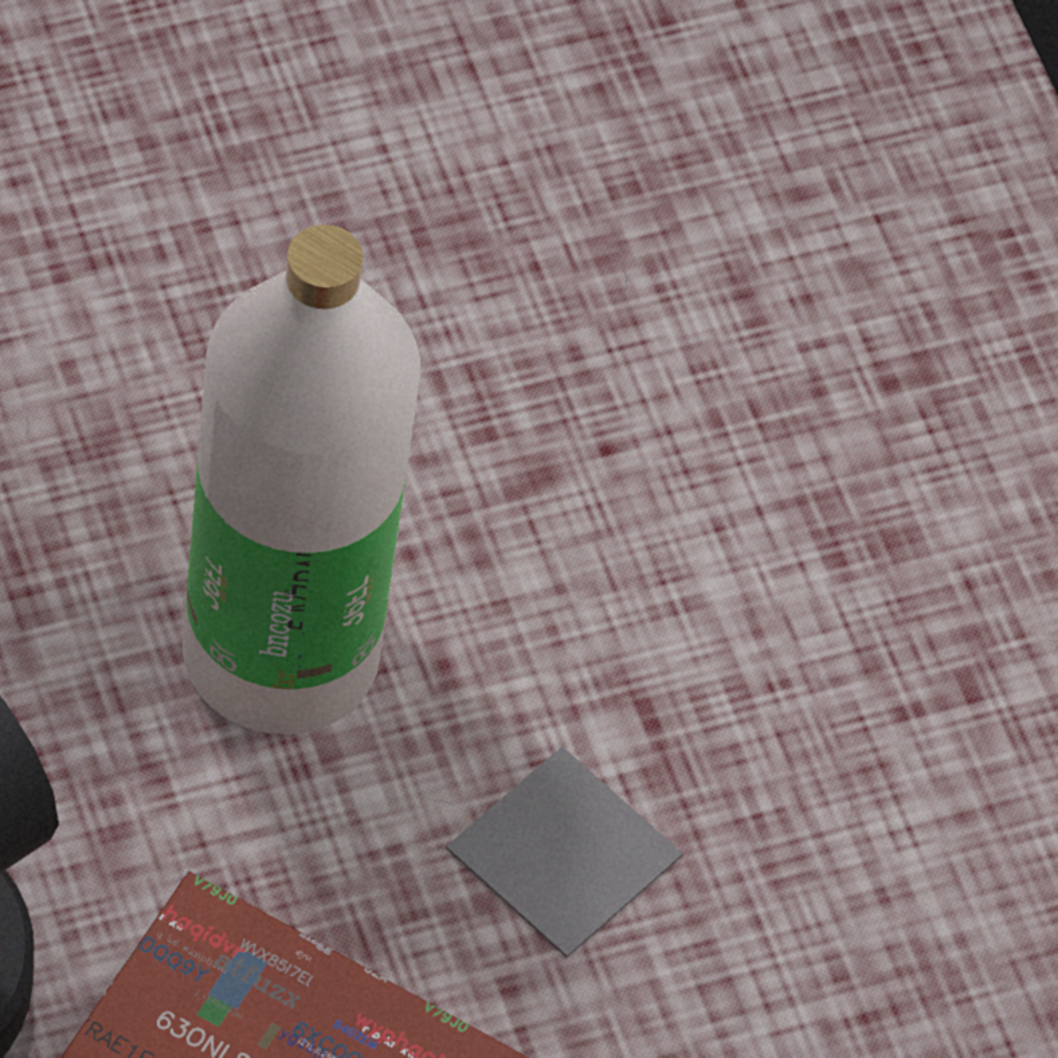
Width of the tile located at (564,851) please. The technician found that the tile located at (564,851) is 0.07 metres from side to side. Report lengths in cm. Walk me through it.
Real size ≈ 7.0 cm (given)
No estimate is needed, so the answer is 7.0 cm.
